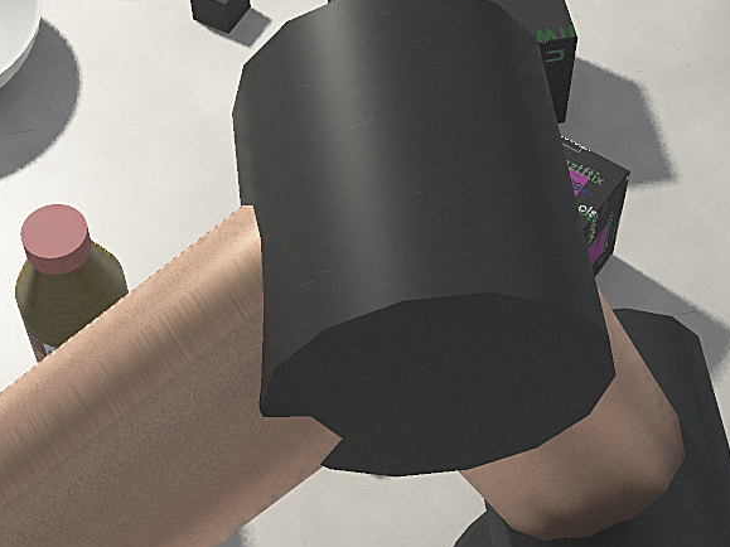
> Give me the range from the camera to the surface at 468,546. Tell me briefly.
Its depth is about 0.741 m.
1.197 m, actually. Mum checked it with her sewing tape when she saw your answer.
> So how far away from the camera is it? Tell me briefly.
It's 1.197 m, as stated.
